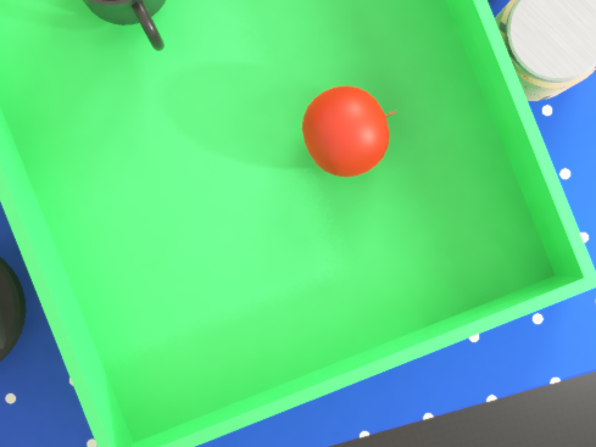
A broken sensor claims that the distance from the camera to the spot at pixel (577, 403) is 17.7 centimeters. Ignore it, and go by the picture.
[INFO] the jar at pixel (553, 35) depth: 111.4 centimeters.
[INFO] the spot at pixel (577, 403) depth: 191.2 centimeters.
